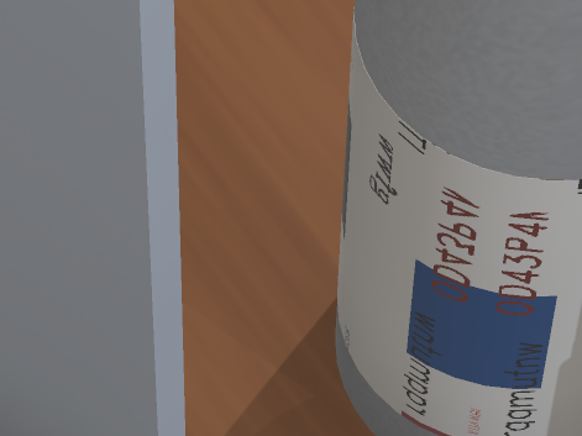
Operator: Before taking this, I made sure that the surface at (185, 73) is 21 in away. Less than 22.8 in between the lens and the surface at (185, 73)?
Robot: Yes
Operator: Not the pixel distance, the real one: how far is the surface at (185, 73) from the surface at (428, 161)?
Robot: 4.8 in
